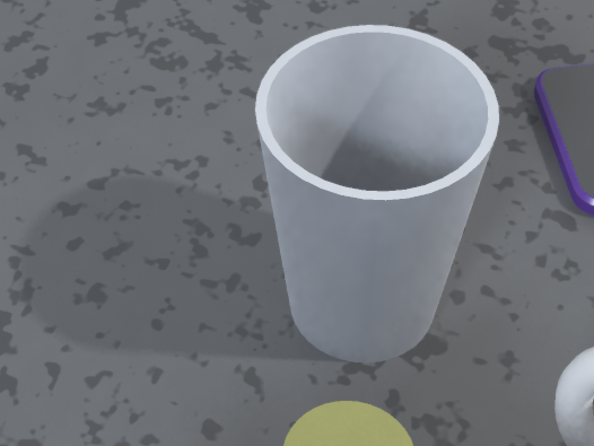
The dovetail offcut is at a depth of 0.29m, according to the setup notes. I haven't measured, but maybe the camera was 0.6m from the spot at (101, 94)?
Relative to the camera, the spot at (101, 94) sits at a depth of 0.51m.
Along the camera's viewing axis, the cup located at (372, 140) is 0.43m out.
